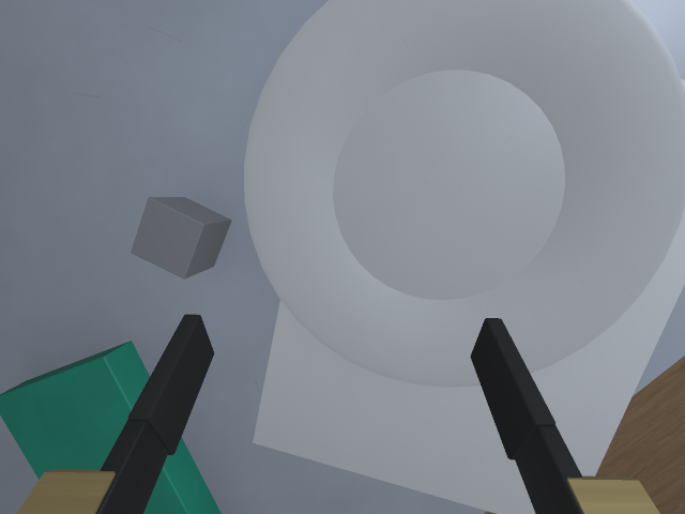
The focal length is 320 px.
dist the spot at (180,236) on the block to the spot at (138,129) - 7.5 cm.
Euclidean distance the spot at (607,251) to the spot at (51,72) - 30.6 cm.
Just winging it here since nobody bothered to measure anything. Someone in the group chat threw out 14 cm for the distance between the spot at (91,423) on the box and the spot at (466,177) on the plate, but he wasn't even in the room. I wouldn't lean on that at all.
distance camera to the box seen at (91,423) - 19.4 cm.
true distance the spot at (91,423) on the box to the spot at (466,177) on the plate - 25.8 cm.
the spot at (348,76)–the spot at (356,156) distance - 3.7 cm.
